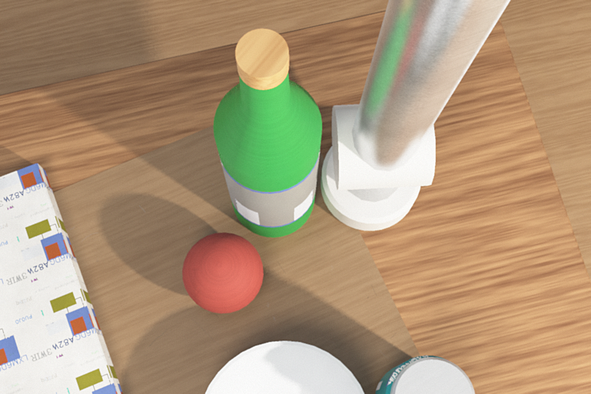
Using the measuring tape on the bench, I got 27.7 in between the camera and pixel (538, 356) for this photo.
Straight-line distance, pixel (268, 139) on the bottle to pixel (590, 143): 44.1 in.
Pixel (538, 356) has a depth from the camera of 27.7 in.
